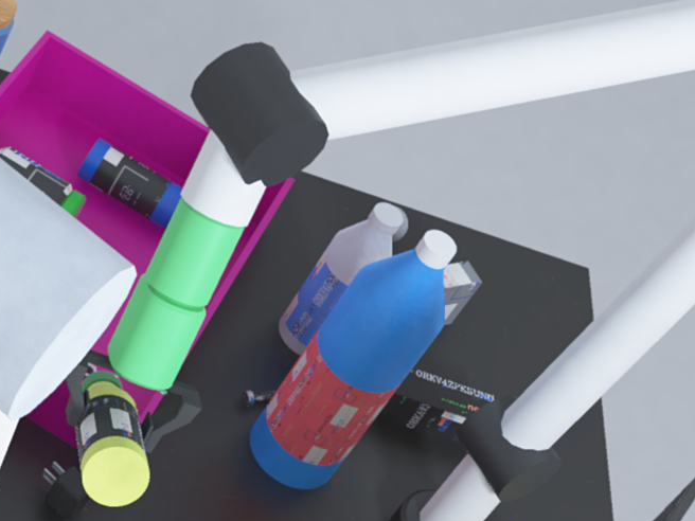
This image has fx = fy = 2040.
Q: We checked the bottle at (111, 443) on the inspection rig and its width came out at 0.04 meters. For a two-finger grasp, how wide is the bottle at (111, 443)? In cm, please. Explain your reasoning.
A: Real span ≈ 4.0 cm (your figure)
There's nothing to calculate: the width is 4.0 cm.
